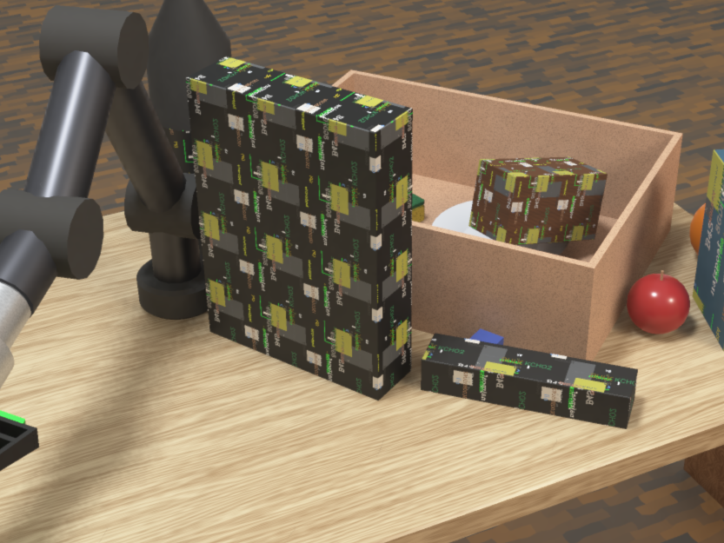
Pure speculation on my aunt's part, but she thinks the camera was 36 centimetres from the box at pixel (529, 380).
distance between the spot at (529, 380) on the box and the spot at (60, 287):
52 centimetres
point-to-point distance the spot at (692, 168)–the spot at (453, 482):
223 centimetres
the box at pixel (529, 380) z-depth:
118 centimetres
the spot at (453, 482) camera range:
112 centimetres
